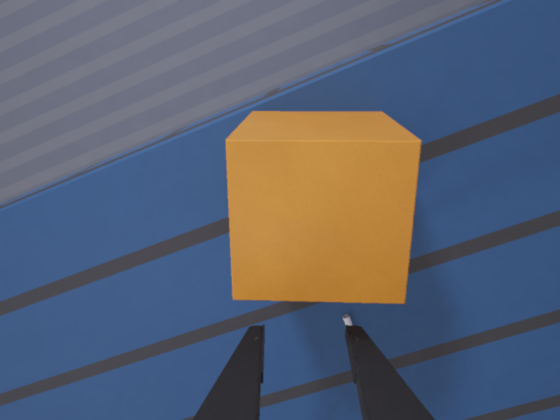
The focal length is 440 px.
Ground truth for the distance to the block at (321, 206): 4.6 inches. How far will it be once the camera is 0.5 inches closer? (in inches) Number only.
4.1
